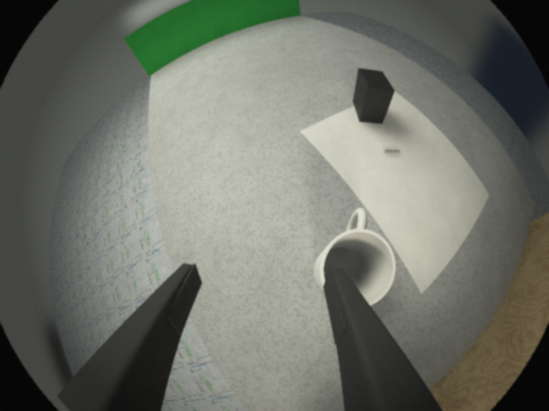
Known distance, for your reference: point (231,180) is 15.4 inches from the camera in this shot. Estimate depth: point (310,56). ~21.6 inches
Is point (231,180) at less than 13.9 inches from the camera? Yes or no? No
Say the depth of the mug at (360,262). ~11.1 inches
